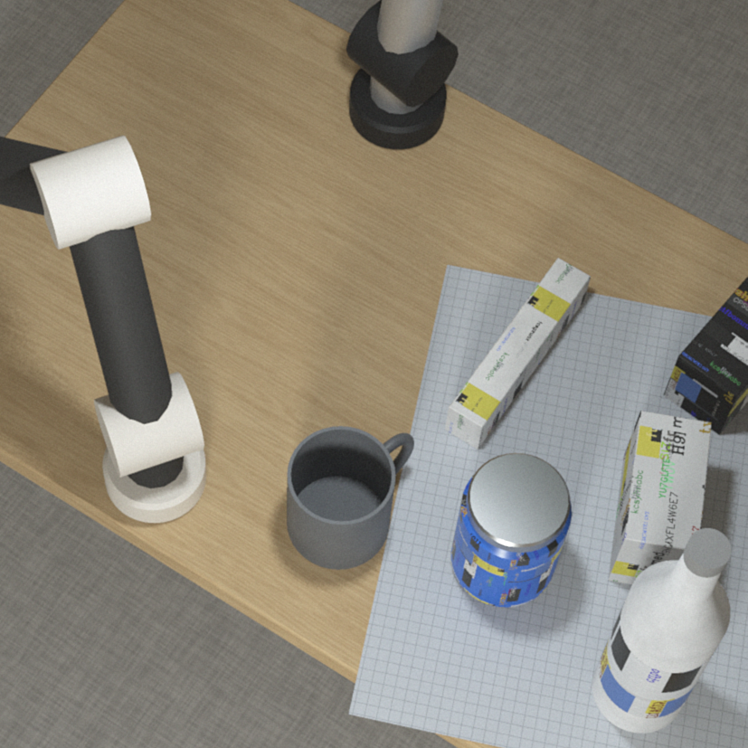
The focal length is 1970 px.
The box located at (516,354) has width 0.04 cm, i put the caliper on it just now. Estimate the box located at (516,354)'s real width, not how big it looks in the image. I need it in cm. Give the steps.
0.04 cm can't be right, so I'll go by the picture.
Distance from the camera ≈ 172.2 cm
Endpoints: (498, 339), (536, 366)
Apparent size = √((536 − 498)² + (366 − 339)²) = 47 px
Actual size = distance from the camera × apparent size ÷ focal length = 172.2 × 47 ÷ 1970 = 4.1 cm
